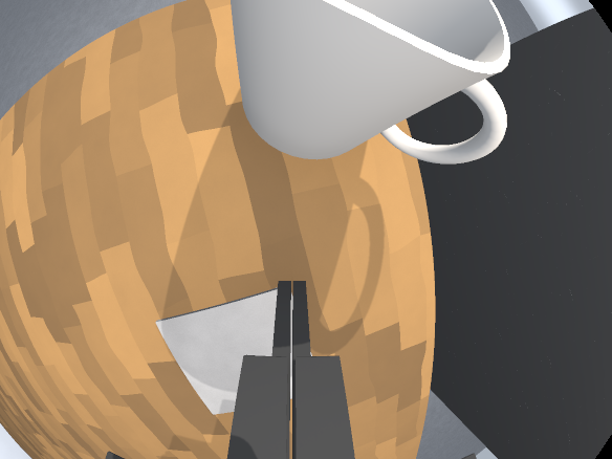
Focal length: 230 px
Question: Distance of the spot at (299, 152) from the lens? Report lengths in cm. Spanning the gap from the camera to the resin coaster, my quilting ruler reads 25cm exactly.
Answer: 12.4 cm

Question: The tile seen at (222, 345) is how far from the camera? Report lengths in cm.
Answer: 13.5 cm

